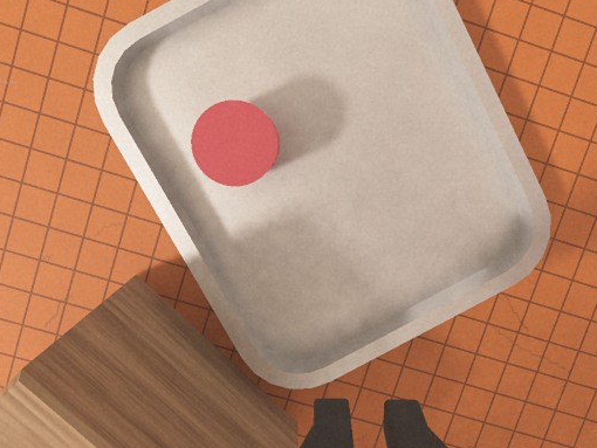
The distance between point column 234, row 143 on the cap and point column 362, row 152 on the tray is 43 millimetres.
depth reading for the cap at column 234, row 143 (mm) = 124
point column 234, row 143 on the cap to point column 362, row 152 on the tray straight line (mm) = 43
